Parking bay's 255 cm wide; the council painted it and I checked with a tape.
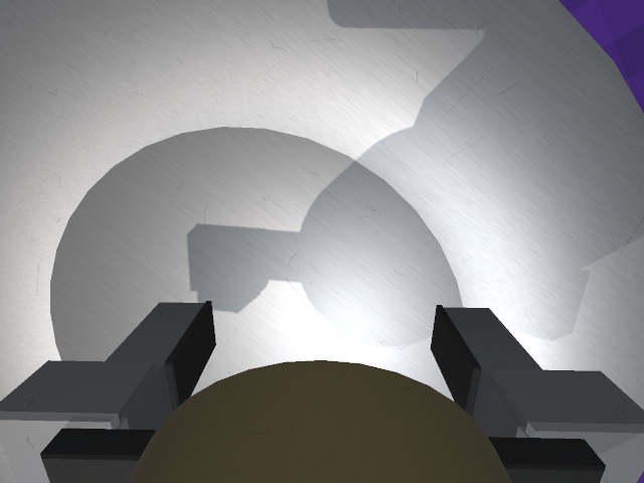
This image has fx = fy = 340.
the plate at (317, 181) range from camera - 11 cm
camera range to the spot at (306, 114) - 10 cm
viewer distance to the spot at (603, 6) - 9 cm
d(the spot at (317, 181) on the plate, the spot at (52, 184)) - 9 cm
